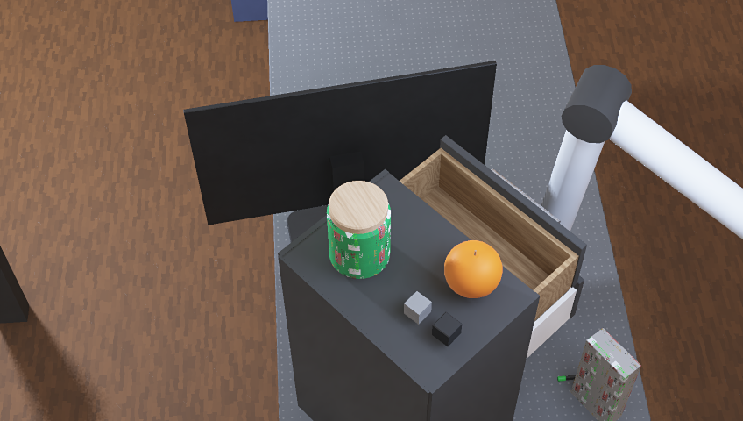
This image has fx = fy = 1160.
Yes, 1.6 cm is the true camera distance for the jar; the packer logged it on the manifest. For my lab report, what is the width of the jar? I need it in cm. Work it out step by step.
1.6 cm can't be right, so I'll go by the picture.
Distance ≈ 155.1 cm
Endpoints: (328, 229), (390, 229)
Size in pixels = 390 − 328 = 62 px
Real size = distance × size in pixels ÷ focal length = 155.1 × 62 ÷ 1160 = 8.3 cm
